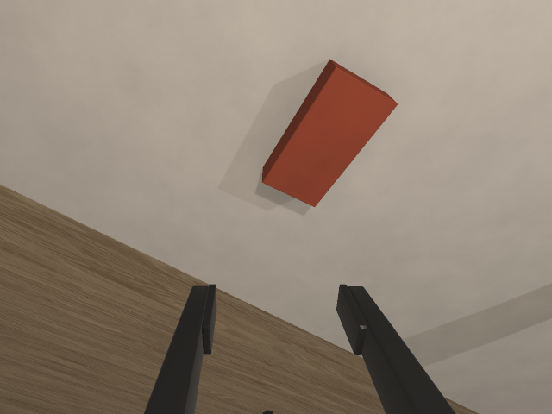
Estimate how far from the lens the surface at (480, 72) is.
28 centimeters

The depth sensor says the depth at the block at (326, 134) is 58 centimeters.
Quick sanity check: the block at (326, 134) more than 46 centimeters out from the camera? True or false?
true

